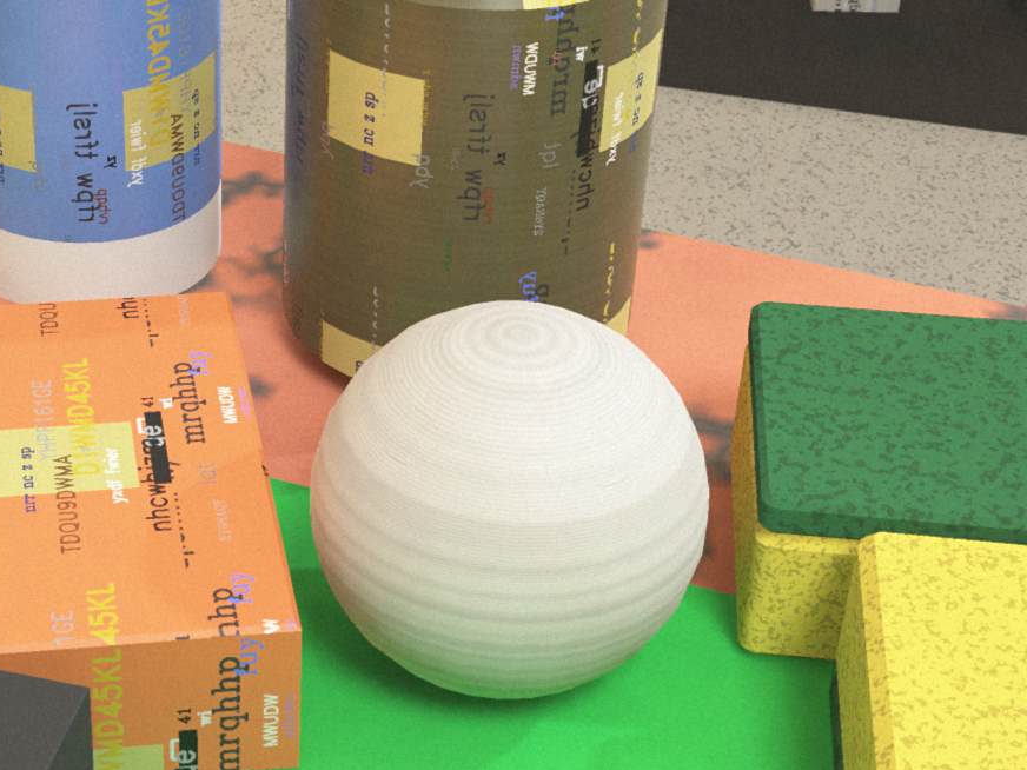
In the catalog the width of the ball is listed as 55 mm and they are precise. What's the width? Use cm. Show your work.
Physical size ≈ 5.5 cm (as stated)
No estimate is needed, so the answer is 5.5 cm.
